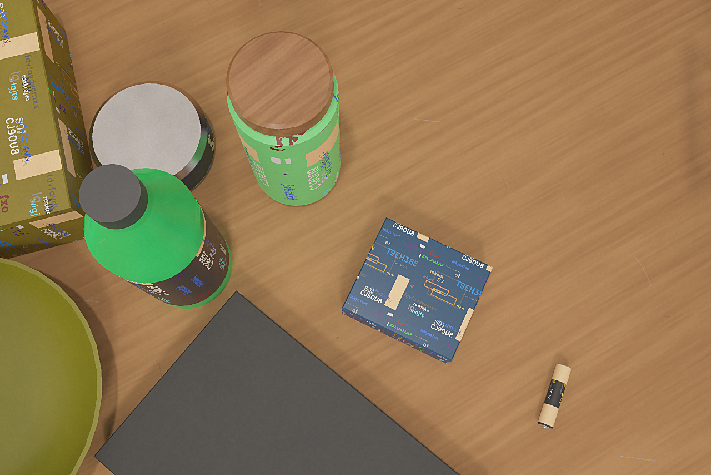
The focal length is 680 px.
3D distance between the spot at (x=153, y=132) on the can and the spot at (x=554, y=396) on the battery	33.7 centimeters.
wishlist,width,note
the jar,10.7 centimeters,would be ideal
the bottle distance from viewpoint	35.9 centimeters.
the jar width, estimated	6.1 centimeters.
